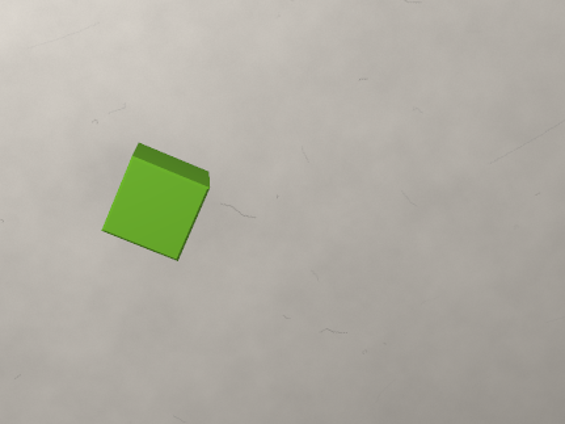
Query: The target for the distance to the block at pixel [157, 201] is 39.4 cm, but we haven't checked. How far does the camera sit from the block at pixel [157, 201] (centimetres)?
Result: Approximately 40.6 centimetres.
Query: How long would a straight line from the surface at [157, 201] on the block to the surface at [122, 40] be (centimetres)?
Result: I'd say 10.3 centimetres.
